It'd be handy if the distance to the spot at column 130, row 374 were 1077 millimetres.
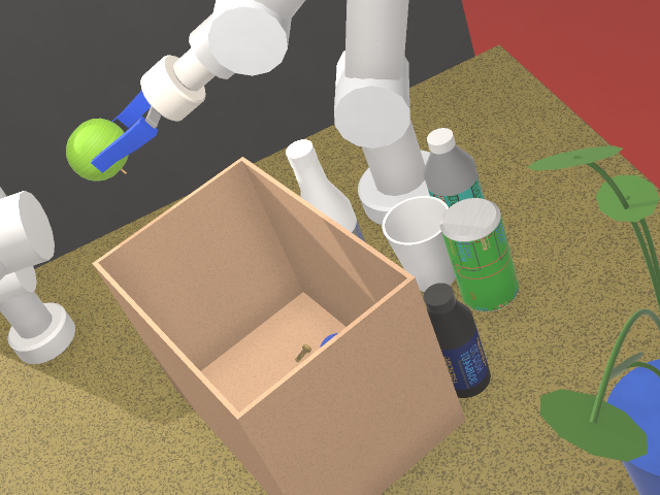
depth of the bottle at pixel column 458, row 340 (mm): 980
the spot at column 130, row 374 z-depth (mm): 1218
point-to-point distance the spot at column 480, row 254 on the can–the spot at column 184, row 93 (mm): 402
